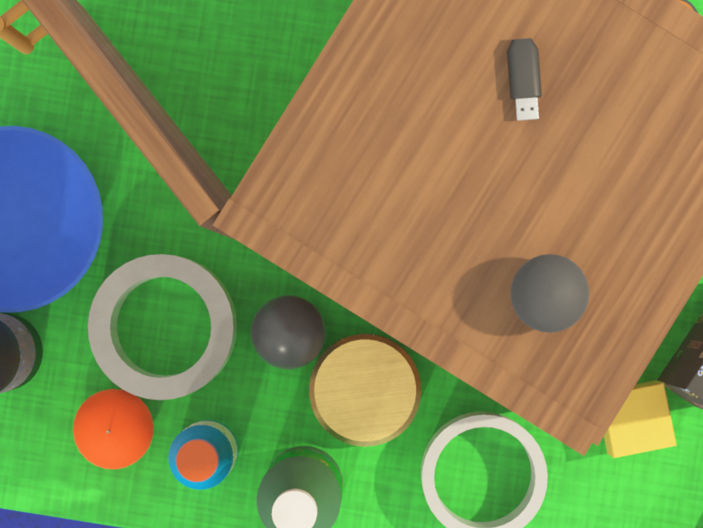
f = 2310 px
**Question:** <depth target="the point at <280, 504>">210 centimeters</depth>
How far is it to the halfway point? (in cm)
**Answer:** 105

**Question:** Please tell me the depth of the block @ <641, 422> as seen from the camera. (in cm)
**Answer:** 235

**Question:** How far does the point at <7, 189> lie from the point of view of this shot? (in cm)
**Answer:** 241

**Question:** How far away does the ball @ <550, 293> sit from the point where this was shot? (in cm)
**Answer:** 168

